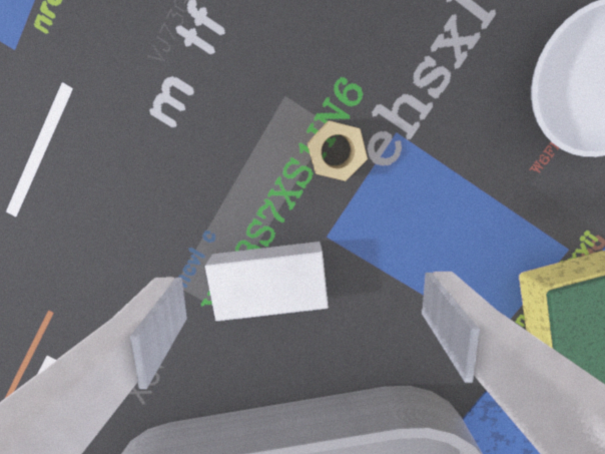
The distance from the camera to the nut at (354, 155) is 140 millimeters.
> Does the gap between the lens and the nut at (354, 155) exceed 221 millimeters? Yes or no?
No.
